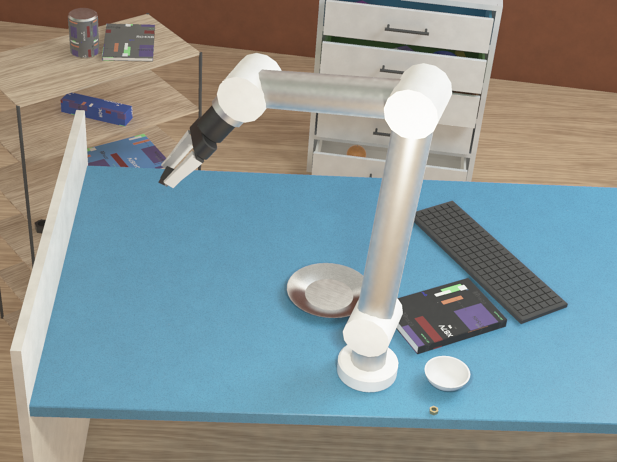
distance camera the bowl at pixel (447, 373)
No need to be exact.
roughly 233cm

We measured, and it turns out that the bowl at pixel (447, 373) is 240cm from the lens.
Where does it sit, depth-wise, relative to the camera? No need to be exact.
240cm

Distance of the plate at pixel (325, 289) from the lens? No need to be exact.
roughly 260cm

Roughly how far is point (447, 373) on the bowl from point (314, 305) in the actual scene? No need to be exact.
roughly 34cm

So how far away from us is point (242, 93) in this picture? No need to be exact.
roughly 213cm

